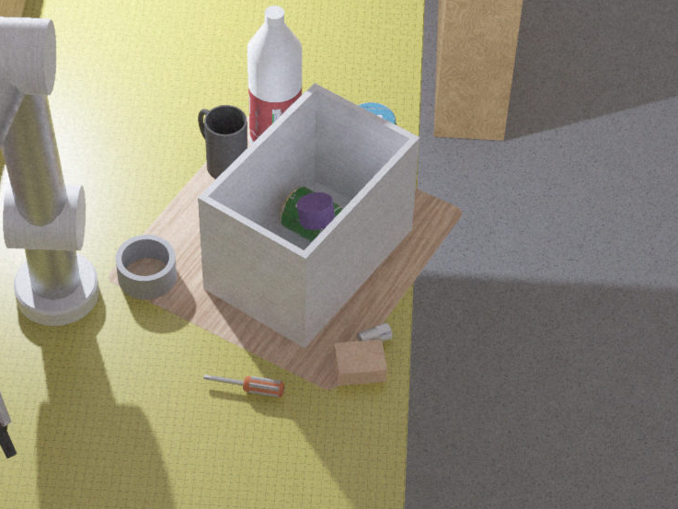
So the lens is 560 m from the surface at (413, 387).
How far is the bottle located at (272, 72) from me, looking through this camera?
Approximately 2.83 m.
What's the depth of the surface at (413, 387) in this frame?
That 560 m doesn't fit this picture. I'd estimate 3.79 m.
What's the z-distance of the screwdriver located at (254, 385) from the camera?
Approximately 2.69 m.
